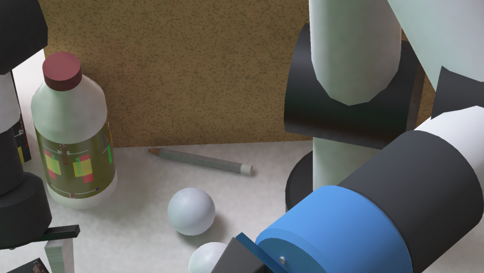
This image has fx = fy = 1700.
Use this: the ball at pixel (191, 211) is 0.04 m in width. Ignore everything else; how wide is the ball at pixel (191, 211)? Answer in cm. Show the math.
True size ≈ 4.0 cm (your figure)
No estimate is needed, so the answer is 4.0 cm.
